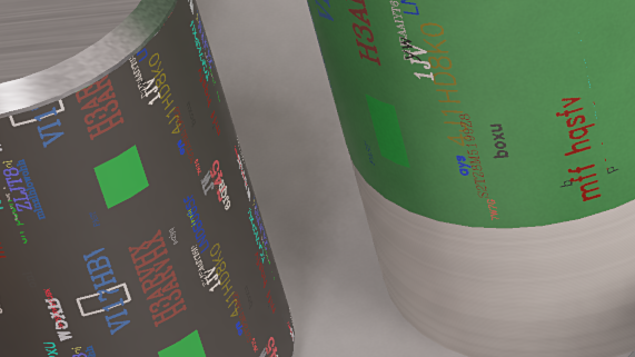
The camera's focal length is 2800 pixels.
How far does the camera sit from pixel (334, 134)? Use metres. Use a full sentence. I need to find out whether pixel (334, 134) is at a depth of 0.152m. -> The range from the camera to pixel (334, 134) is 0.684m.
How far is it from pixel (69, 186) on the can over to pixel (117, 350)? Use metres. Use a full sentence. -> The direct distance between pixel (69, 186) on the can and pixel (117, 350) works out to 0.044m.
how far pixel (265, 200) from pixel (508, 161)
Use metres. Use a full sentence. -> From pixel (265, 200) to pixel (508, 161) it is 0.114m.
